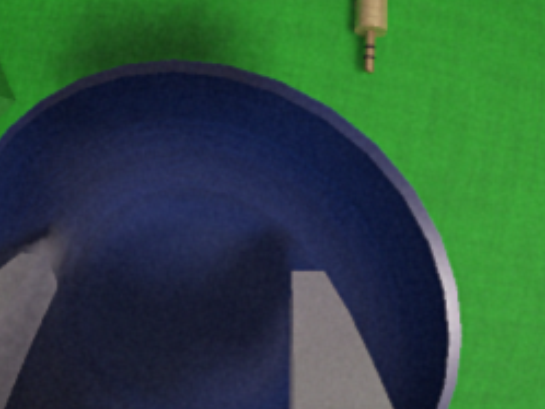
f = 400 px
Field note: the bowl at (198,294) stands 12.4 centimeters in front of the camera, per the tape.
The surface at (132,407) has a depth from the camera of 12.6 centimeters.
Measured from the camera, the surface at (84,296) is 12.7 centimeters away.
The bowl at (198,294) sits 12.4 centimeters from the camera.
